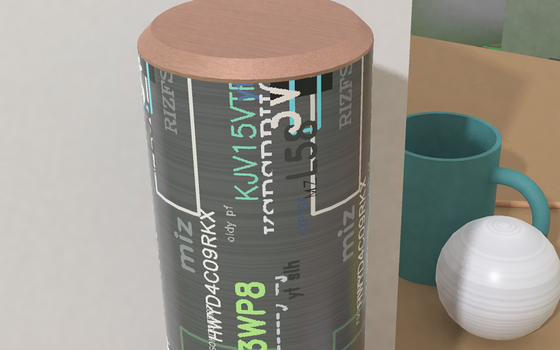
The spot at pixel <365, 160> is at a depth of 255 mm.
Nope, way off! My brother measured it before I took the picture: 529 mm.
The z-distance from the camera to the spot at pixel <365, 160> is 529 mm.
